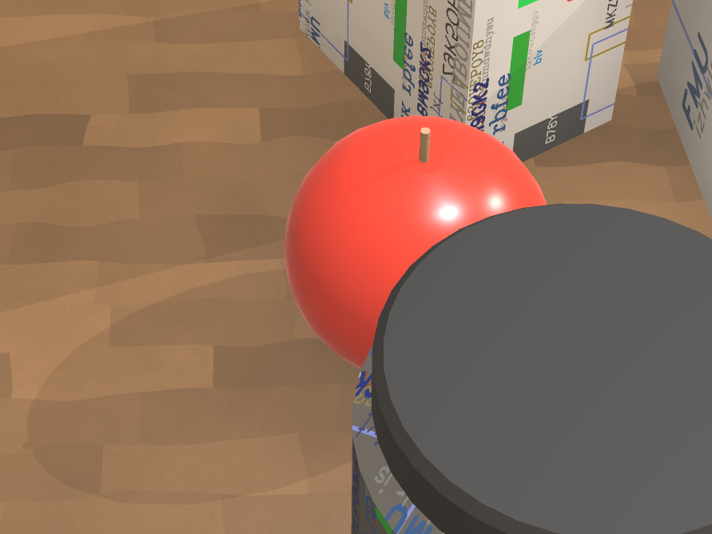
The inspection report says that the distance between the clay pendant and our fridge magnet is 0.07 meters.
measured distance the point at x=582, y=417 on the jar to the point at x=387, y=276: 0.12 meters
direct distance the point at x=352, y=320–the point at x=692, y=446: 0.15 meters
